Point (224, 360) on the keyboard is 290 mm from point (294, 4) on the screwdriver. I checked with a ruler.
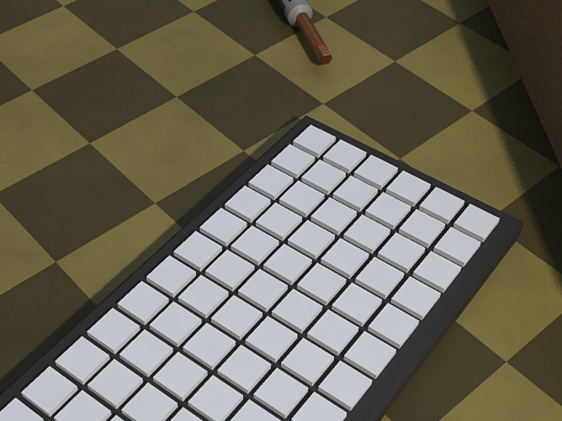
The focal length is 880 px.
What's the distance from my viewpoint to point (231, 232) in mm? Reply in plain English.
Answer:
The depth is 466mm.
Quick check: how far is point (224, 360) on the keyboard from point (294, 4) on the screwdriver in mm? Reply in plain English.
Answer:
Straight line: 290mm.
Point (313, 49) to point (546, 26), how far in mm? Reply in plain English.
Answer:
Straight line: 147mm.
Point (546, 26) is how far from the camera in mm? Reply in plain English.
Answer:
It's 539mm away.
